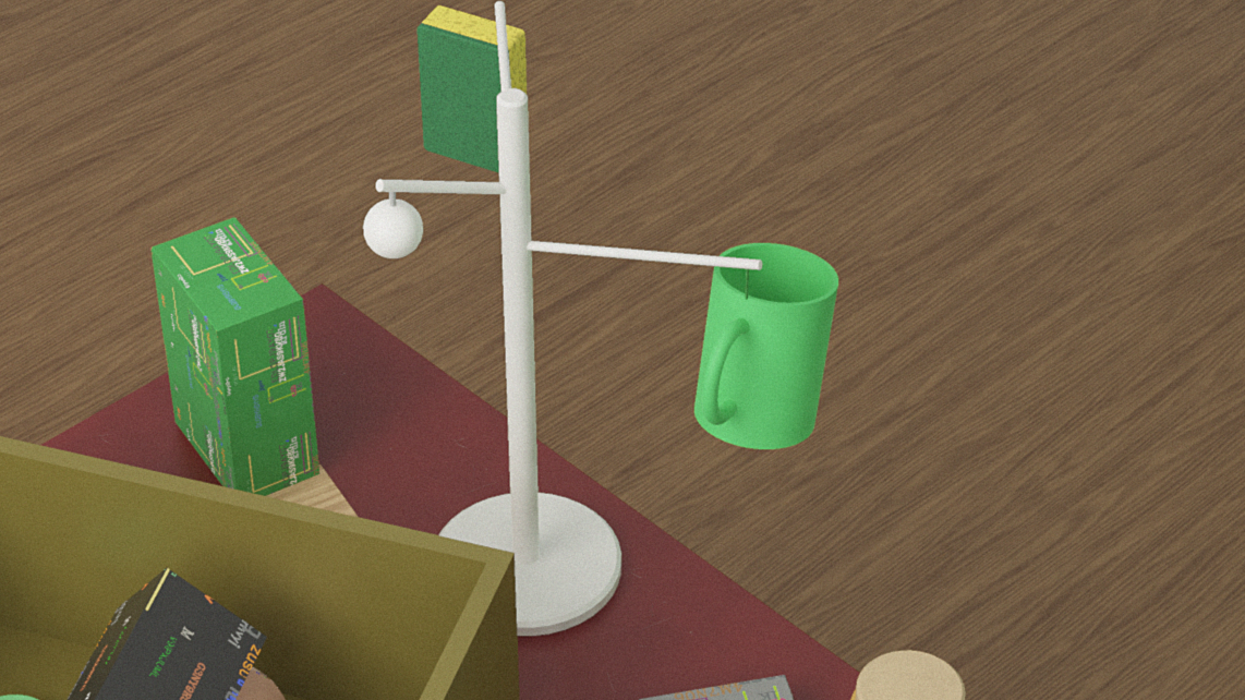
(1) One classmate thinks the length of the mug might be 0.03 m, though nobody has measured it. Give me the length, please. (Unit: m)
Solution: Around 0.13 m
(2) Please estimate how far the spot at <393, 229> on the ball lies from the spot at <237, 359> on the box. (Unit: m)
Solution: Around 0.28 m
